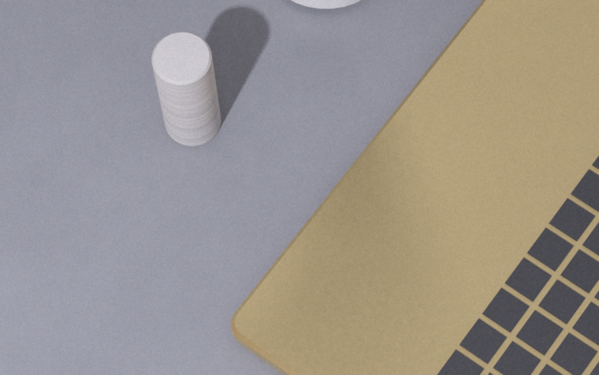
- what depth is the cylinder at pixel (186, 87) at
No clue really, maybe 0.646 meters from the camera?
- 0.838 meters
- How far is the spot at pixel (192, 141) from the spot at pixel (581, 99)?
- 0.194 meters
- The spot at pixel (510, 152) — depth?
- 0.879 meters
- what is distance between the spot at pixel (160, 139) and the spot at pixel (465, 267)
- 0.167 meters
